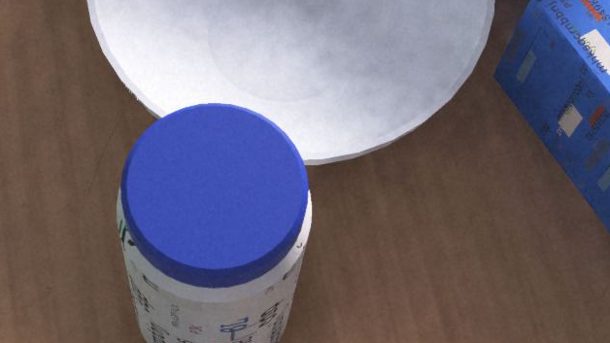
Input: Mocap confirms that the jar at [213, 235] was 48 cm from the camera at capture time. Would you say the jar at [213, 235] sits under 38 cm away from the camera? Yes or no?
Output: no
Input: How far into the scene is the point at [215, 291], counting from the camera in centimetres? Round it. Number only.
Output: 50
